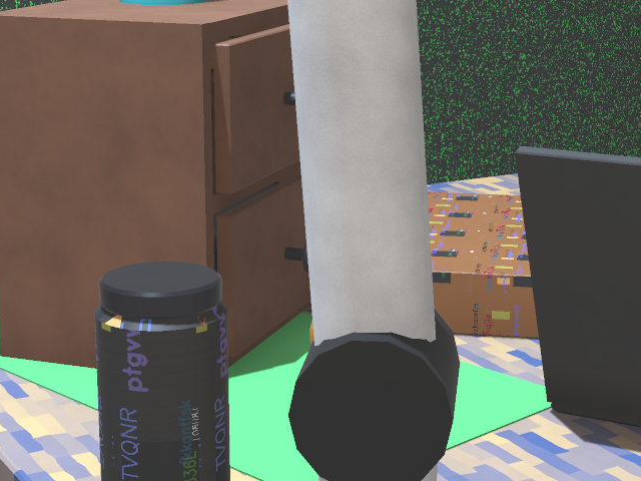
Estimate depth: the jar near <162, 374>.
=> approx. 31.8in
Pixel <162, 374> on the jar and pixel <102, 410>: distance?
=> approx. 1.9in
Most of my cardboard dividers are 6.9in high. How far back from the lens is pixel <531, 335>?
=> approx. 46.3in
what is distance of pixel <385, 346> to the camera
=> approx. 27.5in
